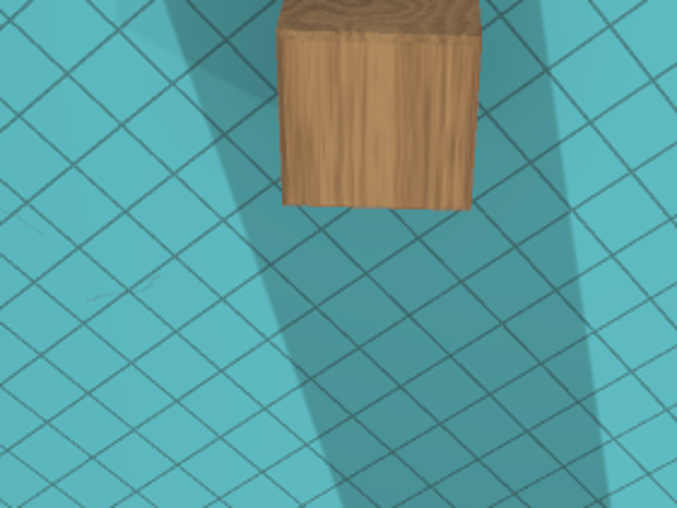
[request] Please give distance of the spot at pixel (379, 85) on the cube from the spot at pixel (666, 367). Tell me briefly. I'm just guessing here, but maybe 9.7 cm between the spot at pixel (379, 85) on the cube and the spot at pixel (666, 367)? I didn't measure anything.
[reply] Estimated: 12.5 cm.
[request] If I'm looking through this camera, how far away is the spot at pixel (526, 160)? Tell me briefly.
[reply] 26.6 cm, roughly.
